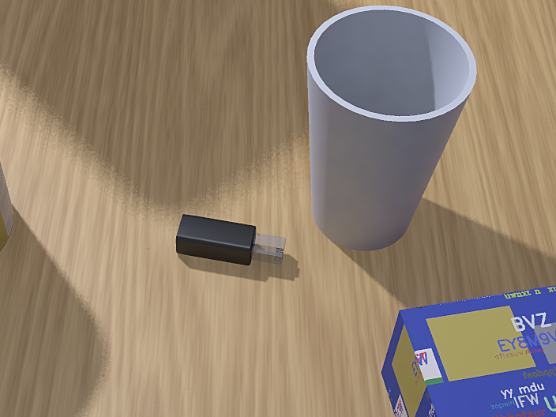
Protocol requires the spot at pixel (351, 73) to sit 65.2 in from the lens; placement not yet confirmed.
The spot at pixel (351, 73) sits 17.1 in from the camera.
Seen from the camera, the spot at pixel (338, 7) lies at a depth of 22.5 in.
